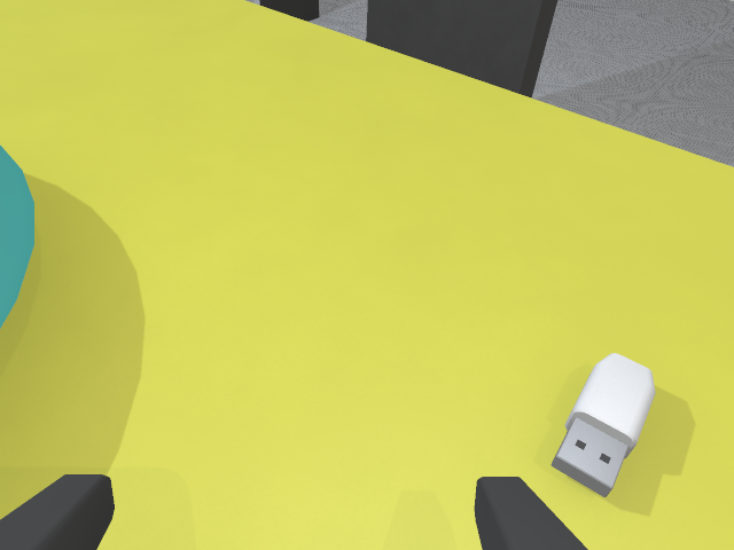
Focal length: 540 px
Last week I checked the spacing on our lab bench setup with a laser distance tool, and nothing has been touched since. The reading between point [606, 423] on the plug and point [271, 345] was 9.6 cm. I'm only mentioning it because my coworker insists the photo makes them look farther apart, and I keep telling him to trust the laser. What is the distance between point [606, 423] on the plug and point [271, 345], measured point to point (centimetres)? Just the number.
9.6
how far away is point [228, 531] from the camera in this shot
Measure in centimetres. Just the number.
12.5
